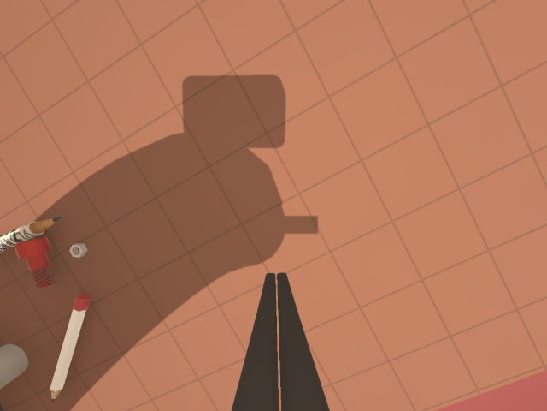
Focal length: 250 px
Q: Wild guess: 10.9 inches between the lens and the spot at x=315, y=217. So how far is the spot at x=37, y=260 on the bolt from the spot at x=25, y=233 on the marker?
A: 0.9 inches
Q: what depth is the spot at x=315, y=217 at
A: 7 inches
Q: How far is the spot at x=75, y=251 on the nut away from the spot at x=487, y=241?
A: 12 inches
